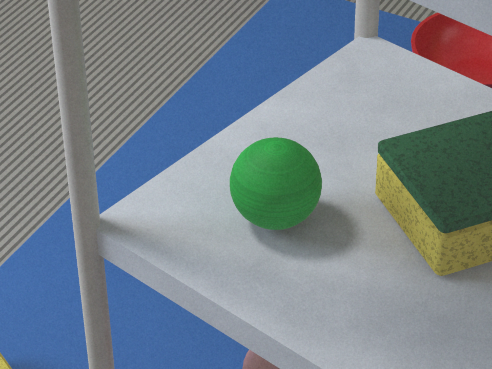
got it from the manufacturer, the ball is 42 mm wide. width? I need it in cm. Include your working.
True size ≈ 4.2 cm, as given
There's nothing to calculate: the width is 4.2 cm.
